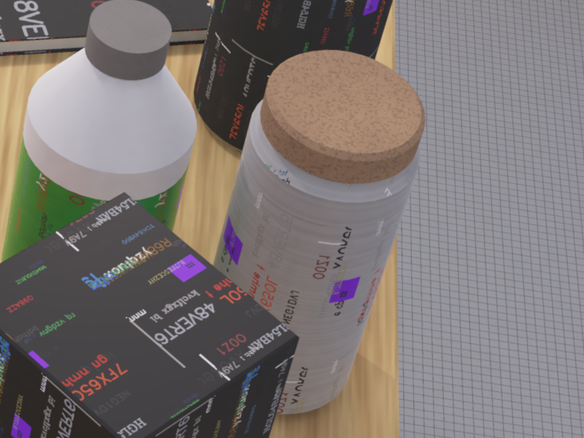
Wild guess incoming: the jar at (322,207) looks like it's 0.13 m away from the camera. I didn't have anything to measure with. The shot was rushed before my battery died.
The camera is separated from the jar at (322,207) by 0.824 m.
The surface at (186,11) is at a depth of 1.061 m.
